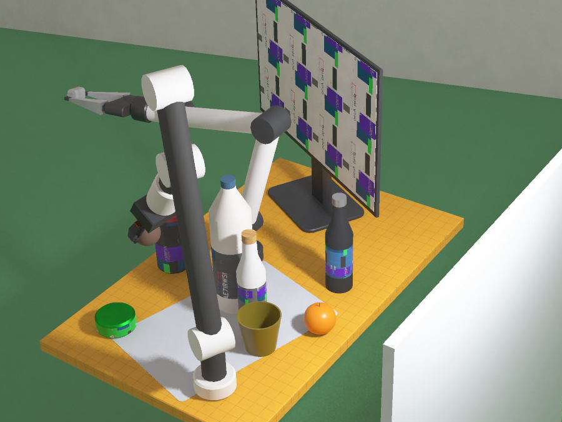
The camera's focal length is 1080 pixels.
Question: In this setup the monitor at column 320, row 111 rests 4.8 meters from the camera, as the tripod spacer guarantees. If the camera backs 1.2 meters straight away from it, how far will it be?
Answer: It works out to 6 meters.

